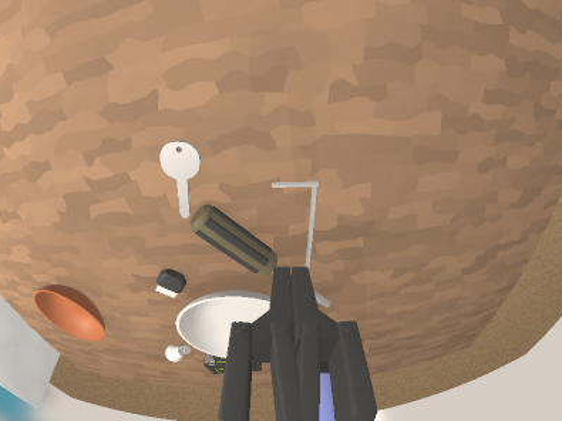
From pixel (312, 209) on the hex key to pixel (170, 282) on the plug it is 135 mm.
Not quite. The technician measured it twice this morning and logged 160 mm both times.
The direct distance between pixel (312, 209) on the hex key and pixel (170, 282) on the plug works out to 160 mm.
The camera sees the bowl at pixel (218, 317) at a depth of 313 mm.
